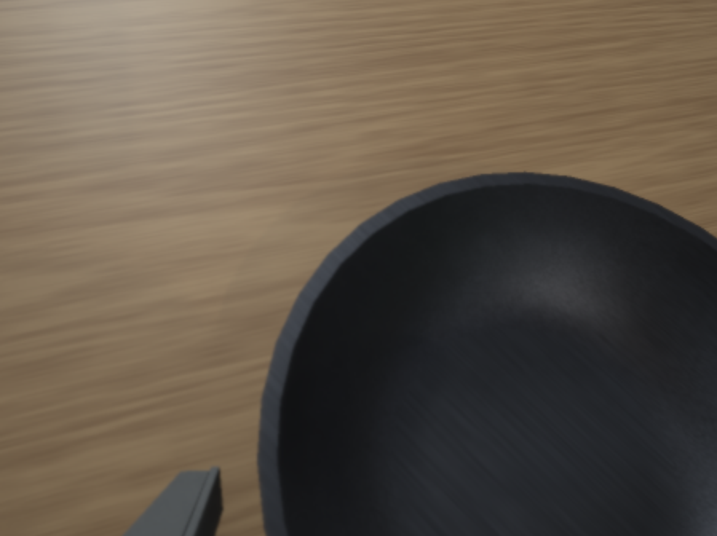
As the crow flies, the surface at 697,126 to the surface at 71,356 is 180 millimetres.
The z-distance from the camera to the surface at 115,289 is 122 millimetres.
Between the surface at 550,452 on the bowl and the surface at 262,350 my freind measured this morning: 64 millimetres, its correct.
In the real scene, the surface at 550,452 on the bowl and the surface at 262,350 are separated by 64 millimetres, point to point.
